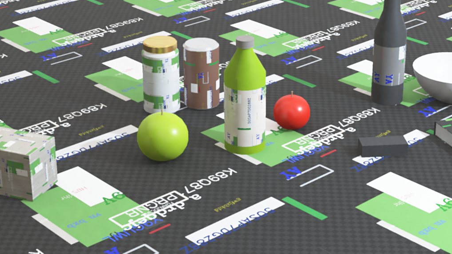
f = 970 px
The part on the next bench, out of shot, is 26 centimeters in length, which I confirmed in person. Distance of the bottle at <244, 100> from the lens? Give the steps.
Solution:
True size ≈ 20.1 cm
Opposite edges: (244, 35), (244, 154)
Apparent size = 154 - 35 = 119 px
Distance = focal length · true size / apparent size = 970 · 20.1 / 119 = 163.8 cm
